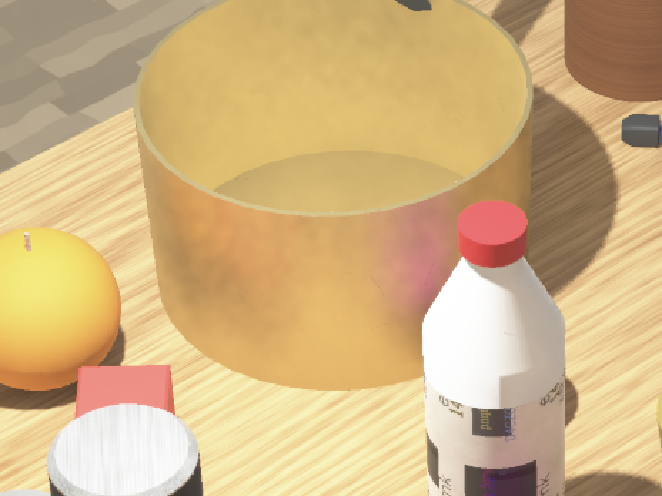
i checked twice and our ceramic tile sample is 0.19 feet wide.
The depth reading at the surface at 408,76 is 5.5 feet.
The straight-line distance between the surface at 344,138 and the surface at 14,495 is 1 foot.
